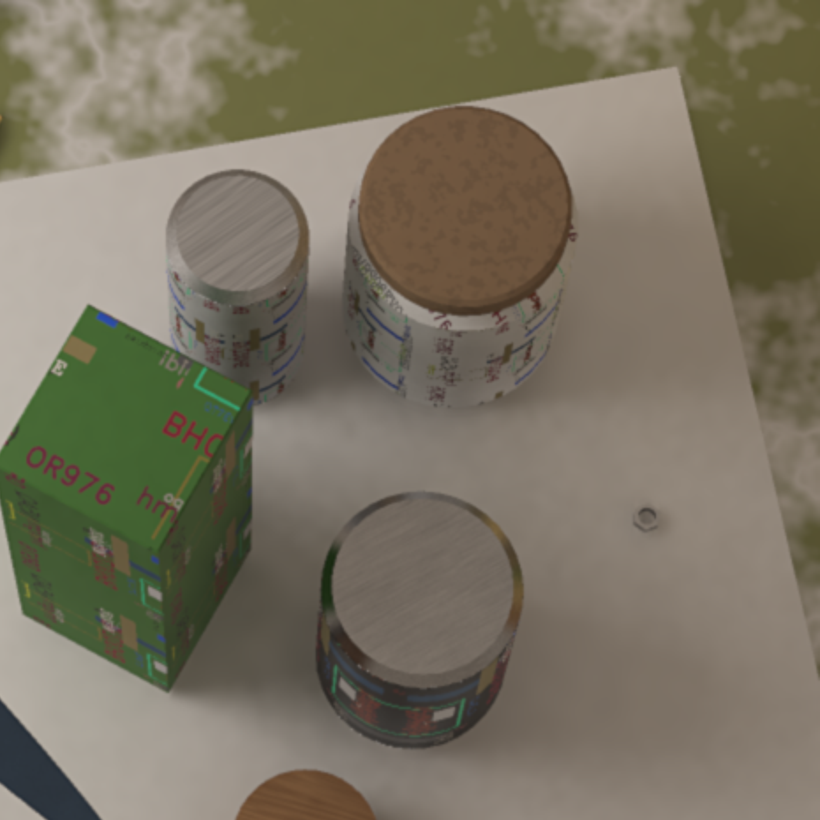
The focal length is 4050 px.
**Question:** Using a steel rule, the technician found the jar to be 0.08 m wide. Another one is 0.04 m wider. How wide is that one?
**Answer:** 0.12 m

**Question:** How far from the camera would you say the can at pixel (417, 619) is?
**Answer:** 1.4 m

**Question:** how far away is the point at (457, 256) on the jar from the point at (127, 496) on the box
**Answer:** 0.18 m

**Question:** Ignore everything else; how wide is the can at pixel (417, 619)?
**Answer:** 0.07 m

